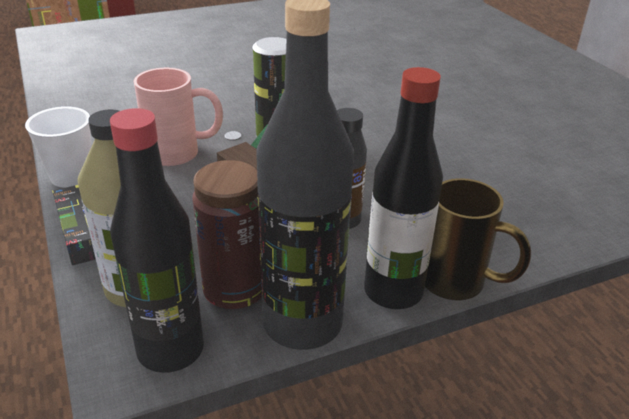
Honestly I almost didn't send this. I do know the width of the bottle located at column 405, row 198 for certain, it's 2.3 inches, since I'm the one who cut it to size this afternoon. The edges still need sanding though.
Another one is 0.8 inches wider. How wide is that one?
3.1 inches
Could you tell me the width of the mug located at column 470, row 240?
3.6 inches
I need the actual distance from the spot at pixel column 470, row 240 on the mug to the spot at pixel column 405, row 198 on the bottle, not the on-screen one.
3.5 inches
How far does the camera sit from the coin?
35.2 inches
